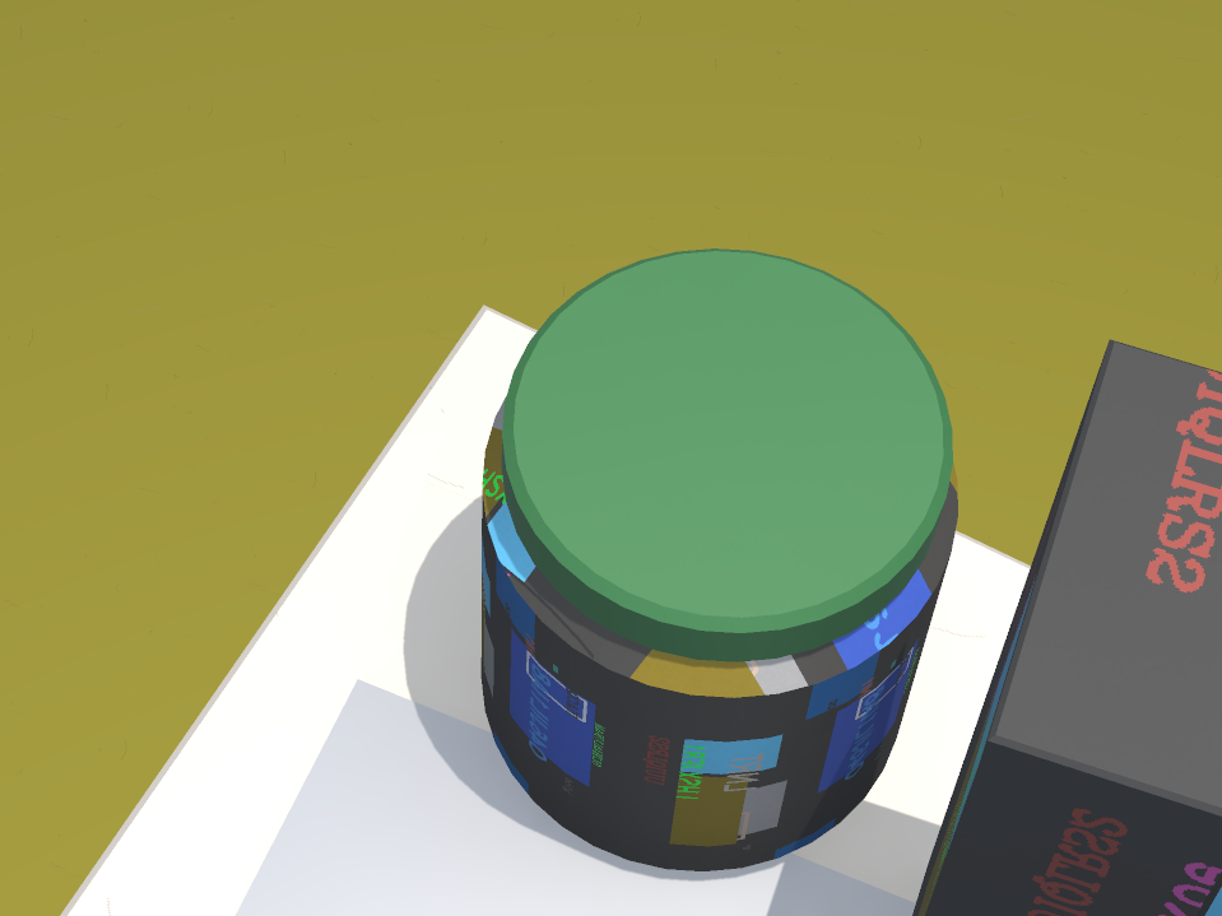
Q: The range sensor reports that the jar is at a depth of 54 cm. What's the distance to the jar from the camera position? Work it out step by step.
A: Distance = 54.0 cm (from the question)
There's nothing to calculate: the depth is 54.0 cm.
